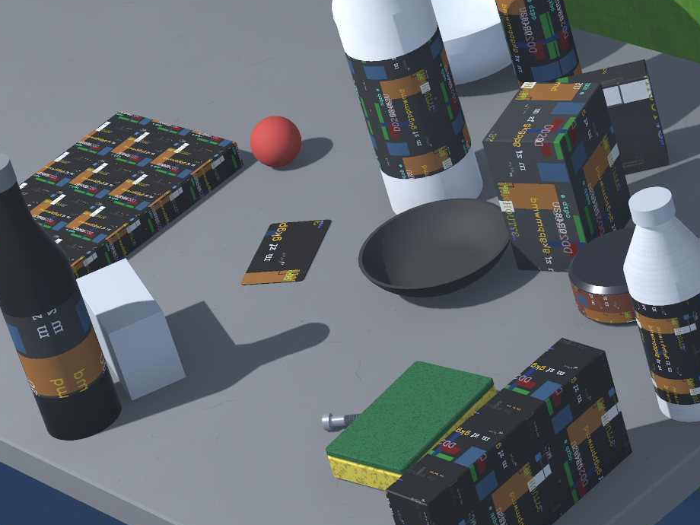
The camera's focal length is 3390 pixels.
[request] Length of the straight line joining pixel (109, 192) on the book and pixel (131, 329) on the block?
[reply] approx 0.28 m
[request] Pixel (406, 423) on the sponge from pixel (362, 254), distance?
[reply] roughly 0.24 m
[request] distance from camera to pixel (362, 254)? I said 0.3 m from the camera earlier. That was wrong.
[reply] Estimated at 2.63 m.
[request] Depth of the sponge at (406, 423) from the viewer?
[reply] Roughly 2.43 m from the viewpoint.
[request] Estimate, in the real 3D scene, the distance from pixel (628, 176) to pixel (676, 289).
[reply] Roughly 0.37 m.
